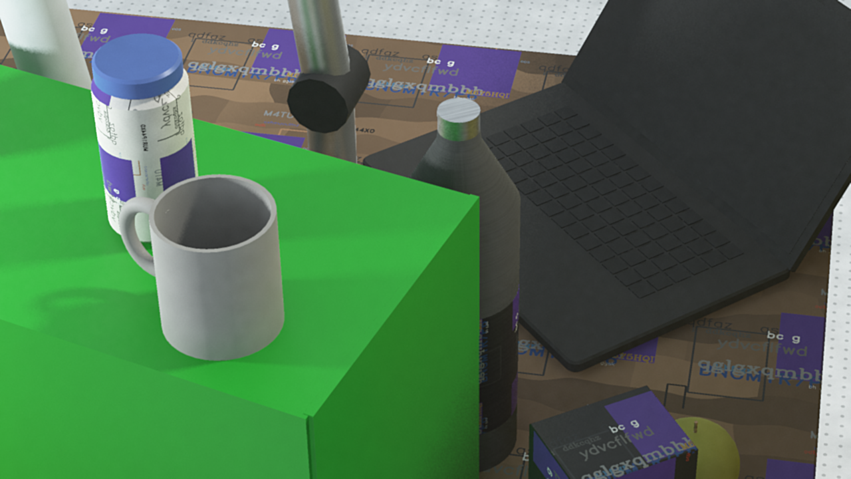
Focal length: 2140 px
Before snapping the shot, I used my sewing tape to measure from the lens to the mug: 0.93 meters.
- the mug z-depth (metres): 0.93
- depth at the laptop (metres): 1.4
